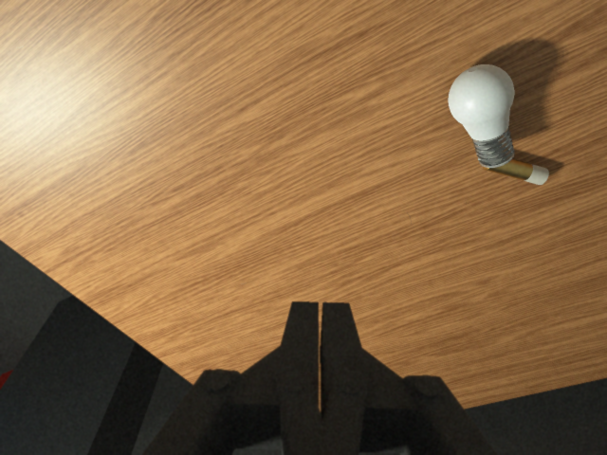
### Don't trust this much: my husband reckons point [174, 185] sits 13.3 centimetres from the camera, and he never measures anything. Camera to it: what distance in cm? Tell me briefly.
Approximately 36.6 centimetres.

